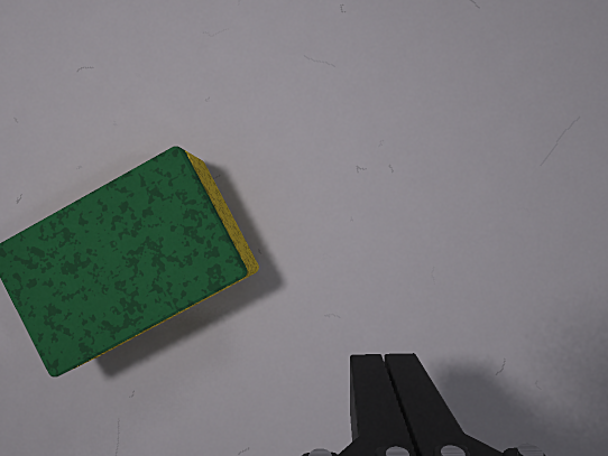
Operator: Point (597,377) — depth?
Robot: approximately 21.4 cm
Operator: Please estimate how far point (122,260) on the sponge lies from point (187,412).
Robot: approximately 8.5 cm
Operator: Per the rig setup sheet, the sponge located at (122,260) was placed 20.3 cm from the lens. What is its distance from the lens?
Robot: 20.3 cm
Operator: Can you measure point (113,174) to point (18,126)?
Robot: approximately 5.8 cm
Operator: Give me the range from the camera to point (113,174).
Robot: approximately 24.3 cm
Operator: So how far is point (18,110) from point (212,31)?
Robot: approximately 11 cm
